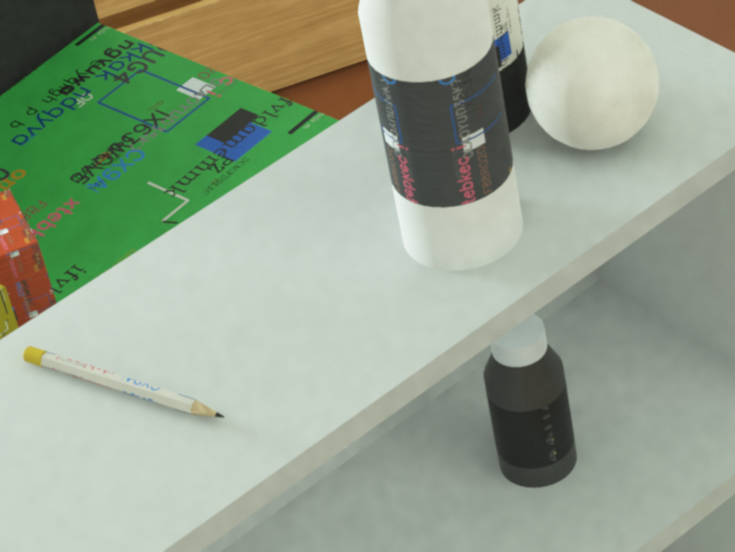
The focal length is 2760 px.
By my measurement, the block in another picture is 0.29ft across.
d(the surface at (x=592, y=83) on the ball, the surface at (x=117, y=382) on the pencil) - 1ft
